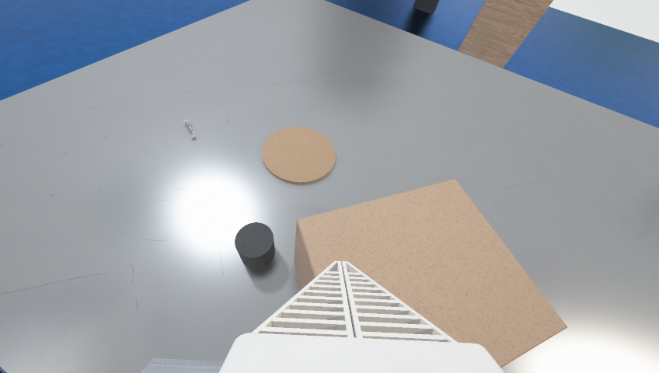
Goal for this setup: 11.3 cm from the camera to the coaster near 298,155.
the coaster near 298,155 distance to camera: 30.4 cm
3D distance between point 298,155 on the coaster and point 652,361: 40 cm
